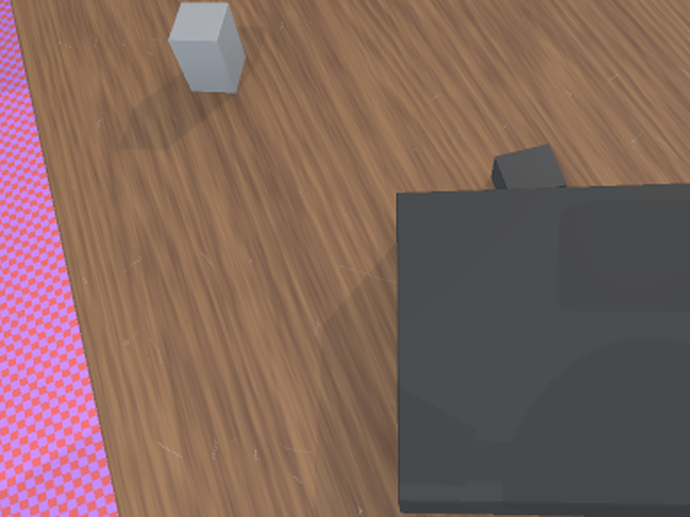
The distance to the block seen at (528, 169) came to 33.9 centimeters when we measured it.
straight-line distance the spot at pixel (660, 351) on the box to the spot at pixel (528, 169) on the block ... 12.8 centimeters
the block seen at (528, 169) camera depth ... 33.9 centimeters
